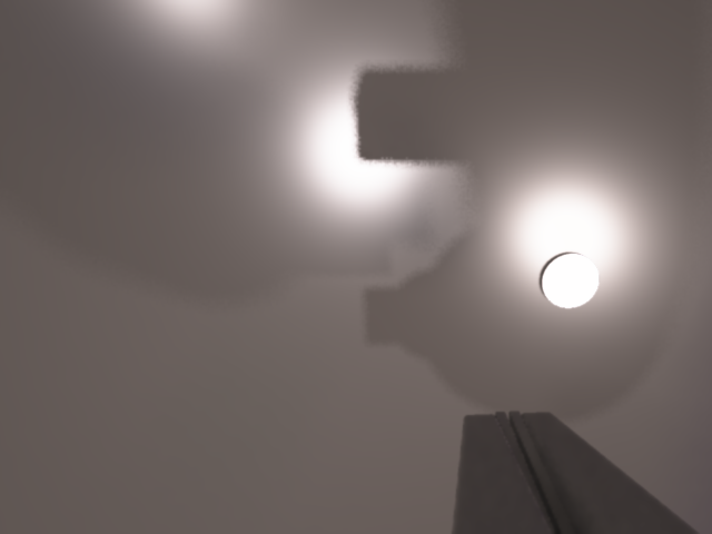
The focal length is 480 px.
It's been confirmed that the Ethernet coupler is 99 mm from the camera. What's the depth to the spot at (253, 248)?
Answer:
173 mm.
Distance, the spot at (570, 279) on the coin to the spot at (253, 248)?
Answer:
112 mm.
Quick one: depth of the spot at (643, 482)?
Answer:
183 mm.
